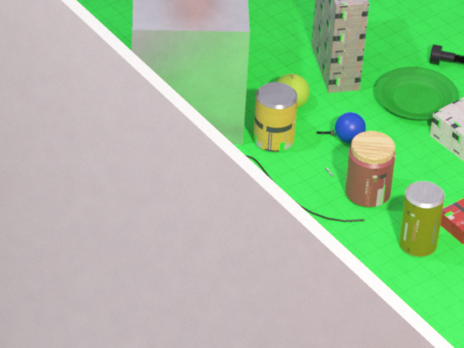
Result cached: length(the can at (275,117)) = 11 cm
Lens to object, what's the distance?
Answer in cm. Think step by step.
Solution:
True size = 11.0 cm (as stated)
Endpoints: (273, 151), (277, 82)
Size in pixels = √((277 - 273)² + (151 - 82)²) = 69 px
Focal length ≈ 2020 px
Distance = focal length × true size / size in pixels = 2020 × 11.0 / 69 = 322.0 cm
